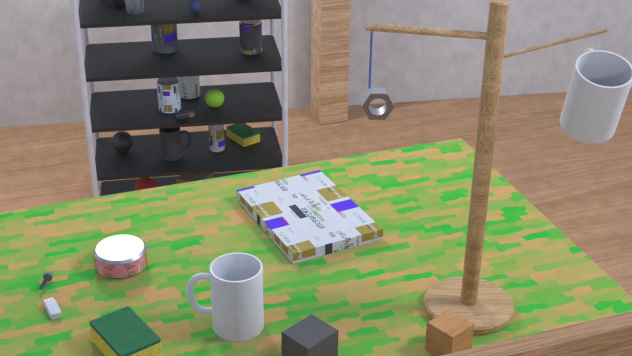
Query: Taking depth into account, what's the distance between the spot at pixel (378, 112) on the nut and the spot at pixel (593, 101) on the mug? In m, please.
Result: 0.28 m.
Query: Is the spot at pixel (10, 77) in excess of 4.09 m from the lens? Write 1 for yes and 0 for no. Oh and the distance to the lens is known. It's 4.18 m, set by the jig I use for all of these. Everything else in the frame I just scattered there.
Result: 1.
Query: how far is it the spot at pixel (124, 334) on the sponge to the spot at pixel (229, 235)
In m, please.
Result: 0.37 m.
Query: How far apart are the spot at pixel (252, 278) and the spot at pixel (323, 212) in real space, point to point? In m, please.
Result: 0.37 m.
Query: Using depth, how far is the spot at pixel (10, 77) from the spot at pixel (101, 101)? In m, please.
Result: 0.8 m.
